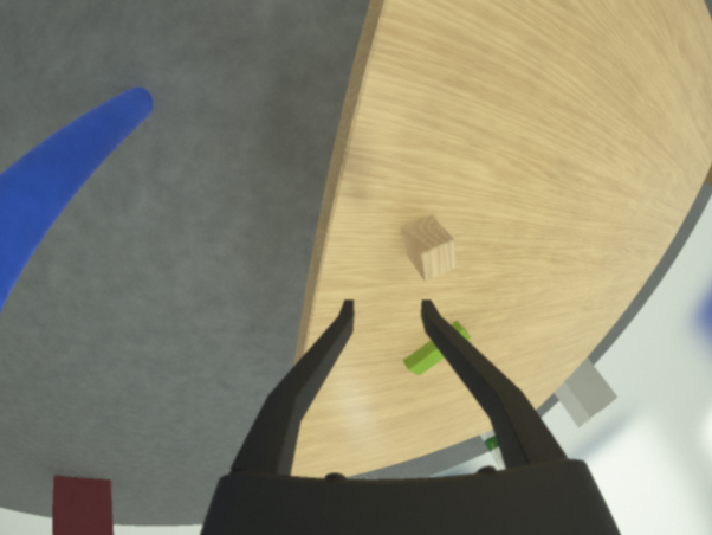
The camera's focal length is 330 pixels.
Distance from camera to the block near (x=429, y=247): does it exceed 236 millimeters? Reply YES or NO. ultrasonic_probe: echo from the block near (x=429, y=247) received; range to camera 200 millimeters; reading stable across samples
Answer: NO.
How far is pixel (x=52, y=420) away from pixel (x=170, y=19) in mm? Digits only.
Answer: 1587
